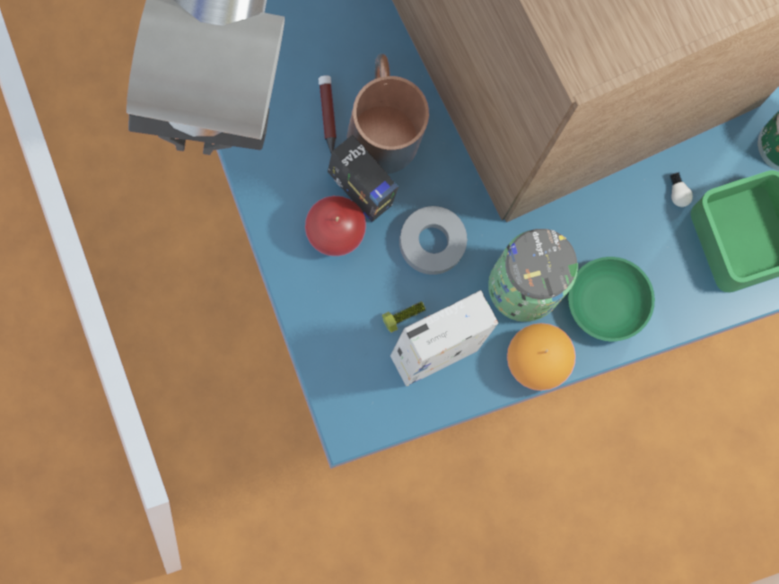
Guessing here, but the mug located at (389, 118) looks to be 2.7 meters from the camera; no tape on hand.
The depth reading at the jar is 2.3 meters.
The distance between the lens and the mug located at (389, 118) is 2.5 meters.
